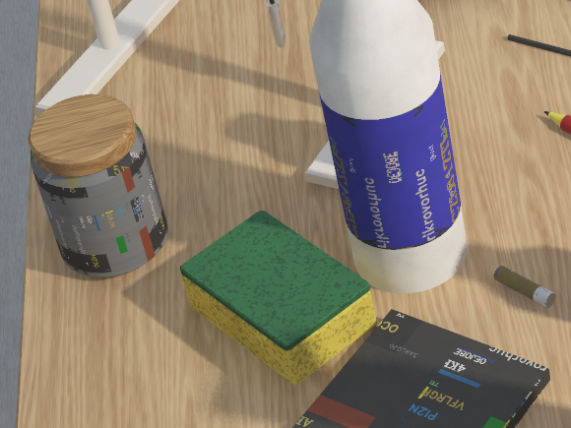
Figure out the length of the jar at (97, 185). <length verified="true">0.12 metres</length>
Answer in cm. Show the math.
Real size ≈ 12.0 cm (given)
No estimate is needed, so the answer is 12.0 cm.
